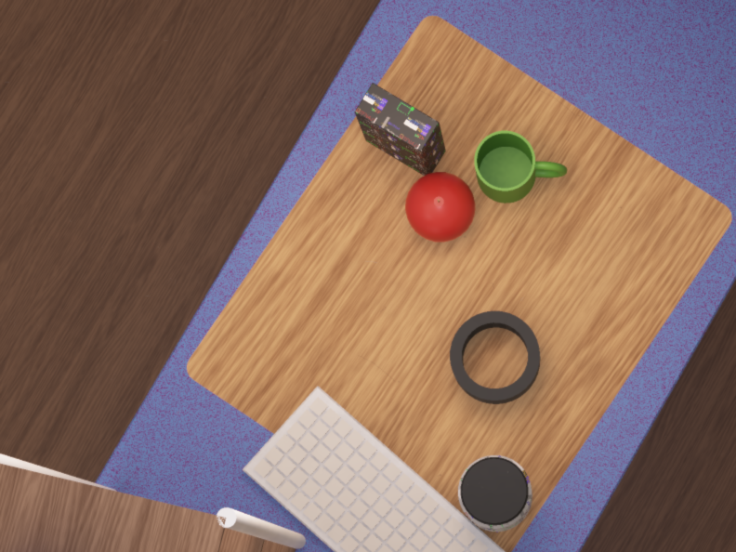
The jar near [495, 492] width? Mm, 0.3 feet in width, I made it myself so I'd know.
0.3 feet.

